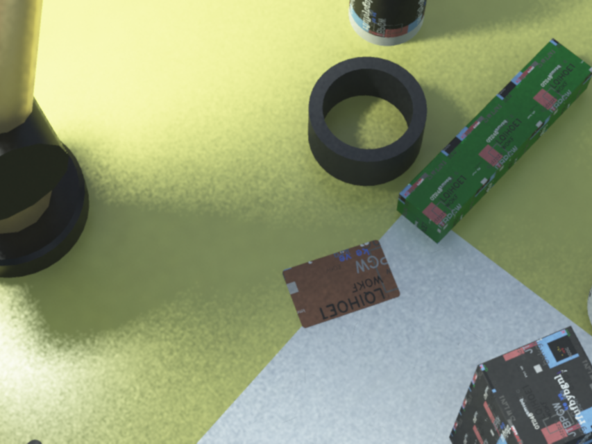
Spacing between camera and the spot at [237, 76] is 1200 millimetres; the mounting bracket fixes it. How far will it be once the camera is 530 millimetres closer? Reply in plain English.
That would be 670 millimetres.

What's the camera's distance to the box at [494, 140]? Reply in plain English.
That's 1137 millimetres.

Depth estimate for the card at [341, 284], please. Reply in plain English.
That's 1124 millimetres.

